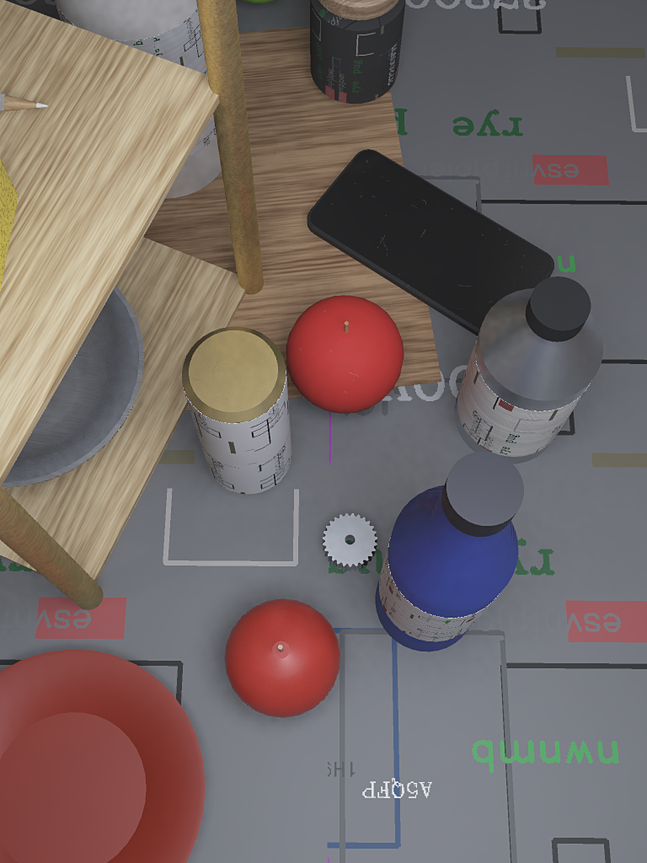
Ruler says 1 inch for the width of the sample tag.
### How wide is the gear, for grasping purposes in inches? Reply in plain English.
Looks like 1.2 inches.

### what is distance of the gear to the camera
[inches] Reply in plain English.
About 24.2 inches from the camera.

